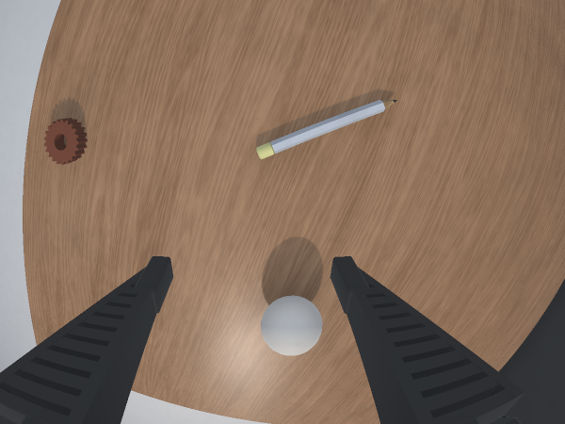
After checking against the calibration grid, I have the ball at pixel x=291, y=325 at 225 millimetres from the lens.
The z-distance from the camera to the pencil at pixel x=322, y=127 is 212 millimetres.
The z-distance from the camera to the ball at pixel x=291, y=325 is 225 millimetres.
